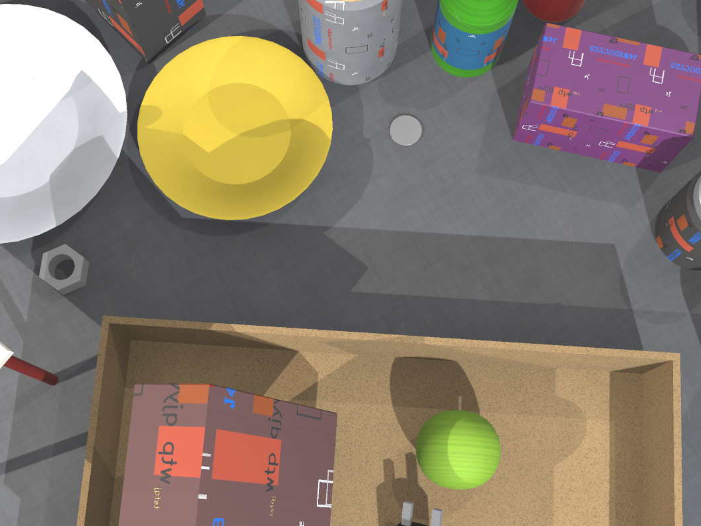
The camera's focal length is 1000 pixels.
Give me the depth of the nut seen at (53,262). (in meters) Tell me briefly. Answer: Depth: 0.771 m.
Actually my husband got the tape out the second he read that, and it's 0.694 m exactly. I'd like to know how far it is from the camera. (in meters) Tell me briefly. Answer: From what you told me, 0.694 m.
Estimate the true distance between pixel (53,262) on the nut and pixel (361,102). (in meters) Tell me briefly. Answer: I get 0.249 m.
